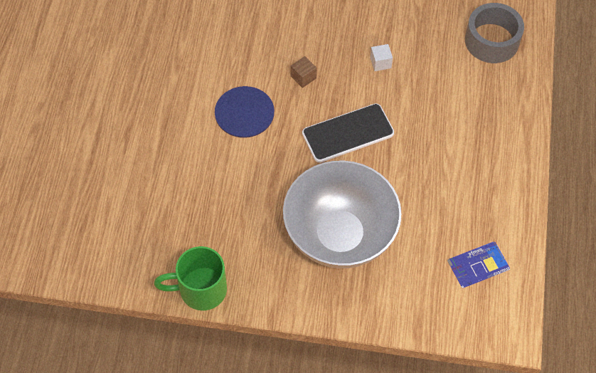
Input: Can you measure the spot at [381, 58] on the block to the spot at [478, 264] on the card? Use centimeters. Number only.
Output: 41
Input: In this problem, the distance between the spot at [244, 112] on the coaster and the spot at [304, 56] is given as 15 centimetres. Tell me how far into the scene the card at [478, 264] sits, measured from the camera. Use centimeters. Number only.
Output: 179
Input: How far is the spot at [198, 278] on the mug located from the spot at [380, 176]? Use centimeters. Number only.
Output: 34
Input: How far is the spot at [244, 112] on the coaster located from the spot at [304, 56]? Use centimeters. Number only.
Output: 15
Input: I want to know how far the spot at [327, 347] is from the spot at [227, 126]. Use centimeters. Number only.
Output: 86
